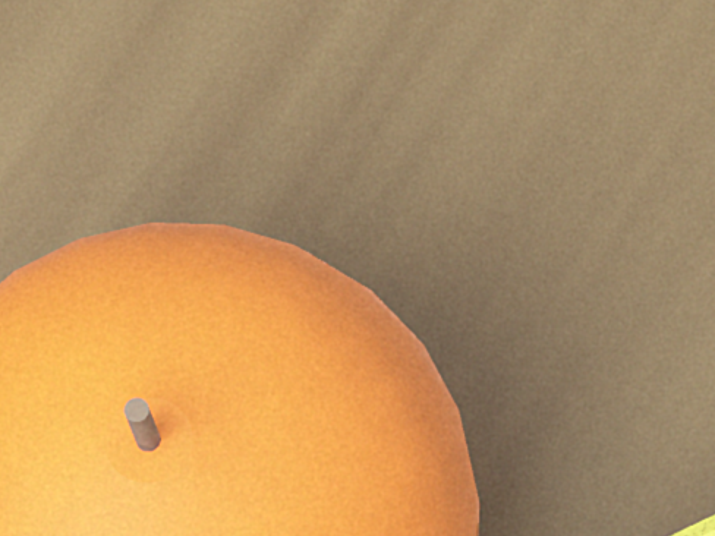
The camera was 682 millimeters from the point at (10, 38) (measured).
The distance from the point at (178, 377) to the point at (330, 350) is 16 millimeters.
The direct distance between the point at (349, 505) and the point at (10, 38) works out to 97 millimeters.
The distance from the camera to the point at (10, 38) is 682 millimeters.
